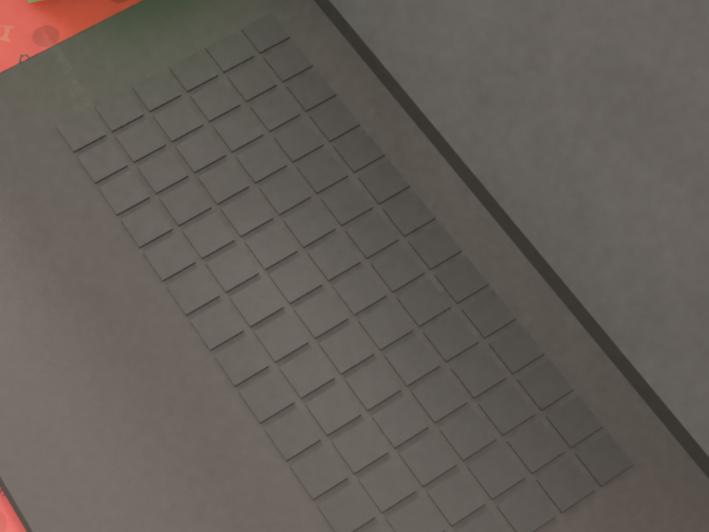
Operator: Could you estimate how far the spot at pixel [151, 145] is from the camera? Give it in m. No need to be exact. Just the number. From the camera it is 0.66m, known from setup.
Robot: 0.66
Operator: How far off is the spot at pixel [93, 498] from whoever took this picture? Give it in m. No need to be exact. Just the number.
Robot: 0.58
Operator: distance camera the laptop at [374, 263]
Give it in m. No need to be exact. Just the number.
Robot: 0.63
